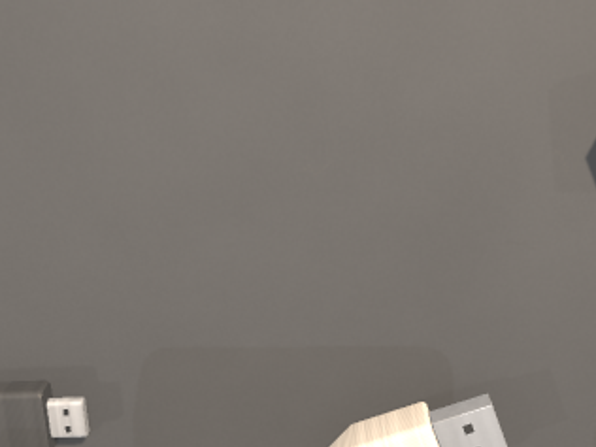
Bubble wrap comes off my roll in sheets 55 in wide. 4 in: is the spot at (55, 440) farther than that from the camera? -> Yes
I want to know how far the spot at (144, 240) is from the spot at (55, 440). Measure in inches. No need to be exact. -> 2 in
